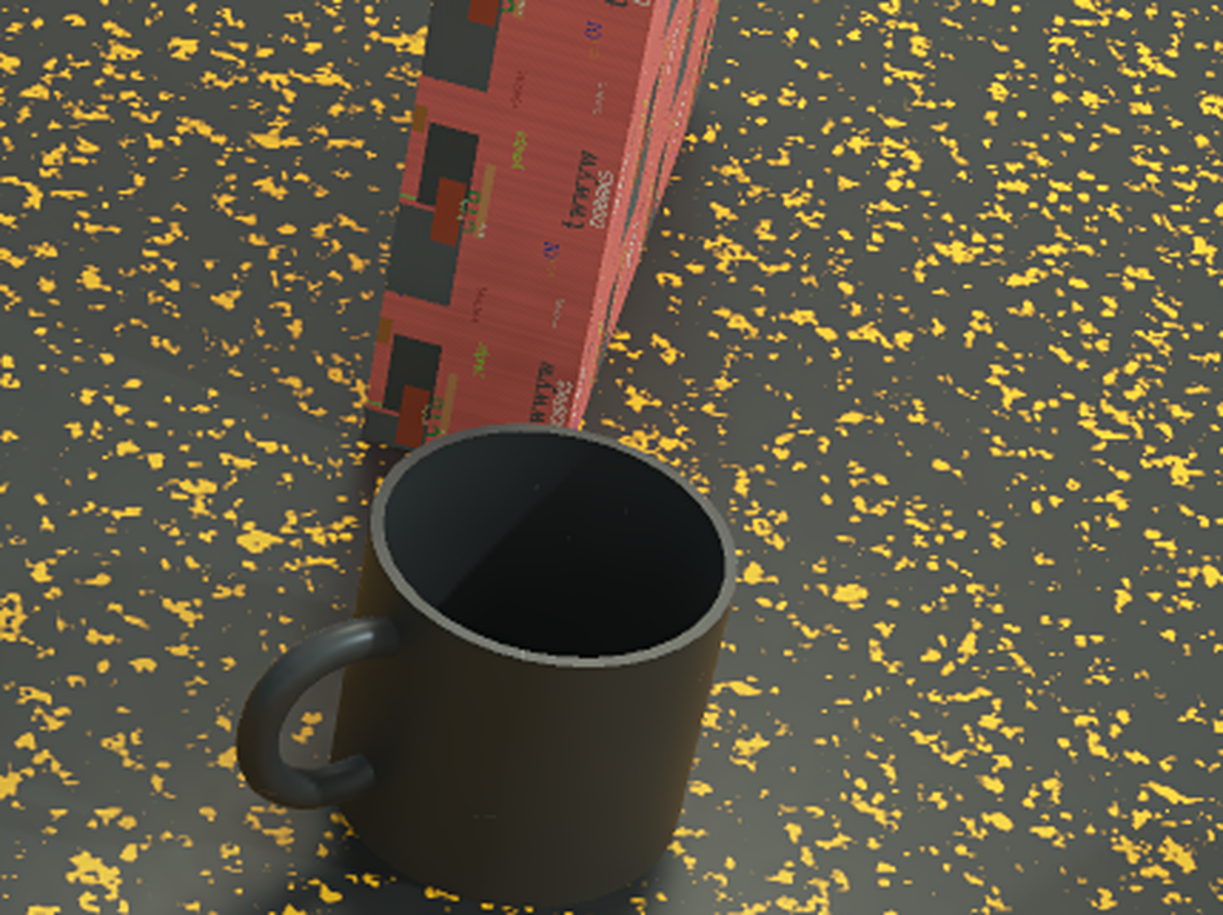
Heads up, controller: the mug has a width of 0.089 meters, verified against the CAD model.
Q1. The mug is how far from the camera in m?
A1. approximately 0.999 meters

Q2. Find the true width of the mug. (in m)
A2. 0.089 meters

